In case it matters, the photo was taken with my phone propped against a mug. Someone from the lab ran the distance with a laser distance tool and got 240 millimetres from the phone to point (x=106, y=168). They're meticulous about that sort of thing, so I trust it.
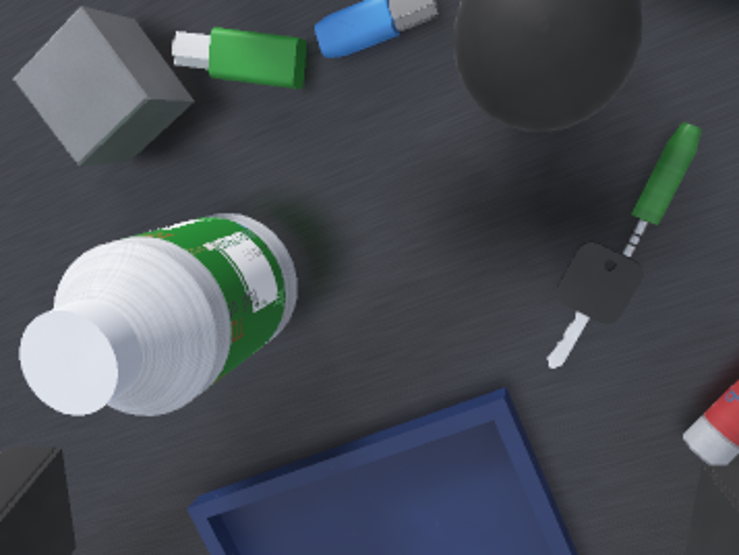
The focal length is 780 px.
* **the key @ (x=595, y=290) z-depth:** 212 millimetres
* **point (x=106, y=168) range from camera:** 240 millimetres
